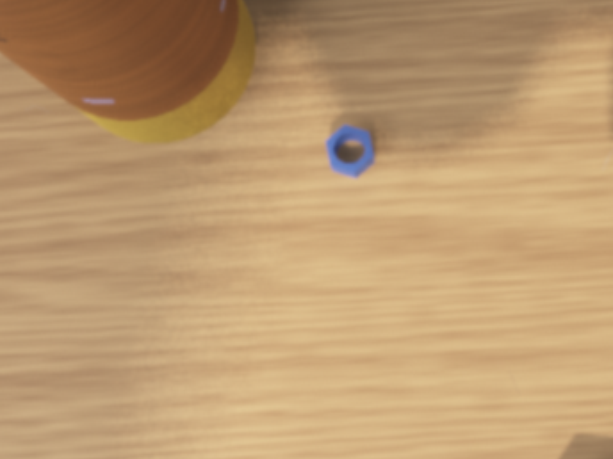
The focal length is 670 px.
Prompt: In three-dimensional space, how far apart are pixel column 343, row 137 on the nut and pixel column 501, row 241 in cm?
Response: 4.2

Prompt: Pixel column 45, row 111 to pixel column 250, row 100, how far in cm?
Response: 4.8

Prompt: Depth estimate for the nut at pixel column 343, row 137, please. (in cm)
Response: 15.1

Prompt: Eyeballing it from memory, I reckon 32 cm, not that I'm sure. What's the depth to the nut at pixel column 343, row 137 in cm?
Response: 15.1

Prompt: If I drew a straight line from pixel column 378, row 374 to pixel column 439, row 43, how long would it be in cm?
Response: 7.6

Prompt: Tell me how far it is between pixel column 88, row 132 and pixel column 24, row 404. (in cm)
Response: 6.3

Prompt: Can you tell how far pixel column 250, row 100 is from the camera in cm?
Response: 16

